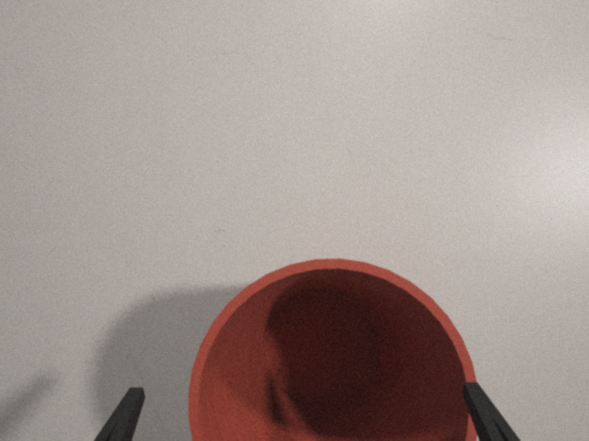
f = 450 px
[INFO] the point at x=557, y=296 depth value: 213 mm
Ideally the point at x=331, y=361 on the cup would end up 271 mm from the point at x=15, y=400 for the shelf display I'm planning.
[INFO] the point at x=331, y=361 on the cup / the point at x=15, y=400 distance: 153 mm
